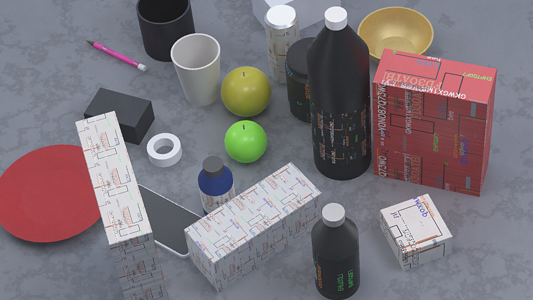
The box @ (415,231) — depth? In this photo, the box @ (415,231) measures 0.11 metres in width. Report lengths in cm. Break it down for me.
Physical size = 11.0 cm (given)
Opposite edges: (388, 241), (443, 221)
Apparent size = √((443 - 388)² + (241 - 221)²) = 59 px
Focal length ≈ 1250 px
Distance from the camera = focal length × physical size / apparent size = 1250 × 11.0 / 59 = 233.1 cm
